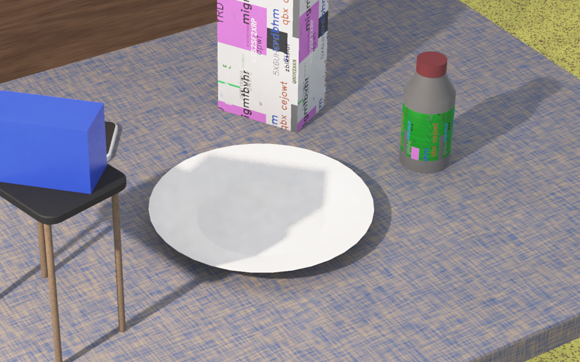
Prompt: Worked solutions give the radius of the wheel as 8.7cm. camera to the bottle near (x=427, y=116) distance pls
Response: 162cm.

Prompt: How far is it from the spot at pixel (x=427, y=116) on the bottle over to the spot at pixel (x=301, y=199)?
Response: 15cm.

